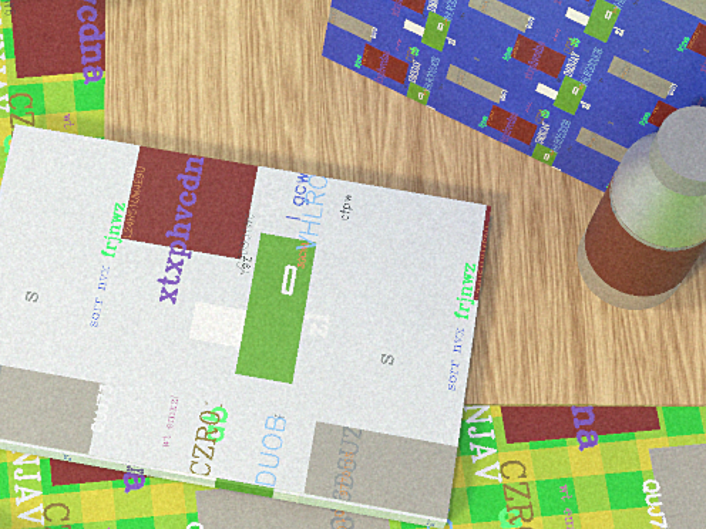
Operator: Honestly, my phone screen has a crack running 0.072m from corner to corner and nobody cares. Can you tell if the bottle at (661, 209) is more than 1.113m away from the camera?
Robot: no
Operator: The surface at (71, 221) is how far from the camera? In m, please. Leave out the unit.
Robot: 0.822
